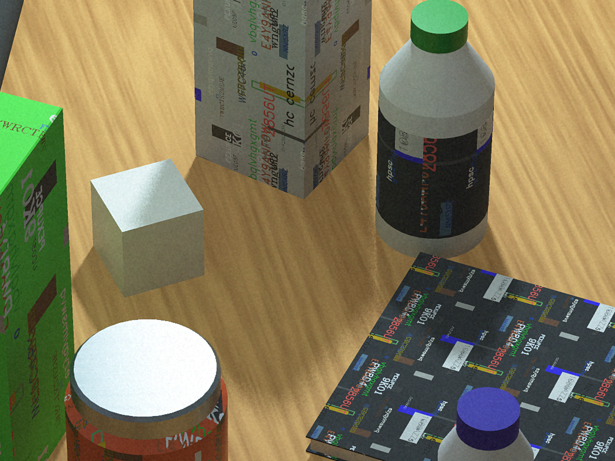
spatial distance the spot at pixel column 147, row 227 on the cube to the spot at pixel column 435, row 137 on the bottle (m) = 0.16
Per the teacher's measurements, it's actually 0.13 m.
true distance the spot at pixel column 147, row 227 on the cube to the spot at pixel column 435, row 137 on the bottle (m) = 0.13
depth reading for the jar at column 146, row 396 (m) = 1.35
